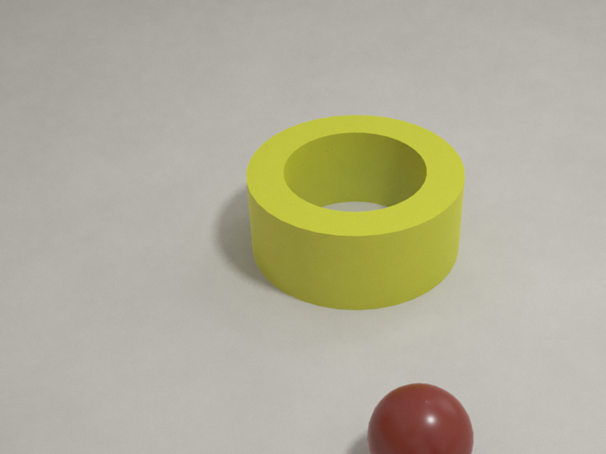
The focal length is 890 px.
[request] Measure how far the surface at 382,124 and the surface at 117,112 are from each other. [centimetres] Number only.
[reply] 21.3
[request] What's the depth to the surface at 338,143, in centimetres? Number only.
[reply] 50.6
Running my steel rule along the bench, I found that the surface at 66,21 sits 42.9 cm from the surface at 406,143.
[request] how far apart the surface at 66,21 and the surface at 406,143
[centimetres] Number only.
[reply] 42.9
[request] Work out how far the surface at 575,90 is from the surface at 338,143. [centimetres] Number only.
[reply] 23.9
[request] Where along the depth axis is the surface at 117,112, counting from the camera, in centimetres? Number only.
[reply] 68.8
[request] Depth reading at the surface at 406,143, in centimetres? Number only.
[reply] 53.9
